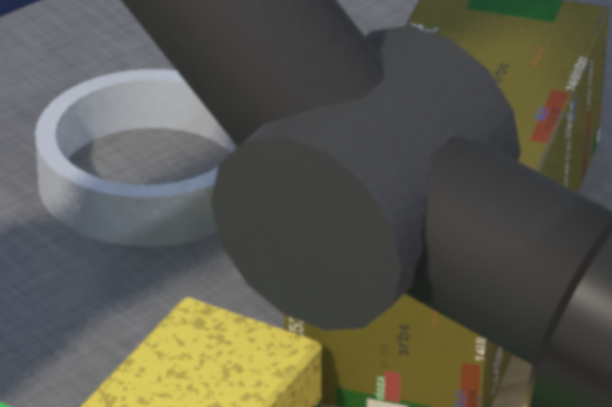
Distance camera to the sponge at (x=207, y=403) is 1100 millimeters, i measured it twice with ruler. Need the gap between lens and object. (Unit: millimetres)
Measured from the camera, the sponge at (x=207, y=403) is 1100 millimeters away.
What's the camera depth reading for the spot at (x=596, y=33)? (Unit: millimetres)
The range from the camera to the spot at (x=596, y=33) is 1247 millimeters.
